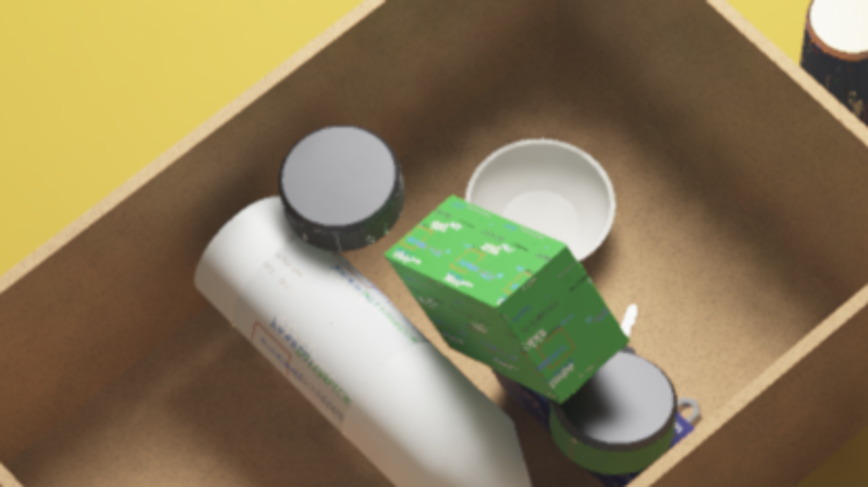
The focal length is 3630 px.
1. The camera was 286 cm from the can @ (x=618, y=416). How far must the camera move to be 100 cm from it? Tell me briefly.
Going by the figure you gave, it's 186 cm.
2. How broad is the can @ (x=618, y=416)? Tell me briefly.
10 cm wide.
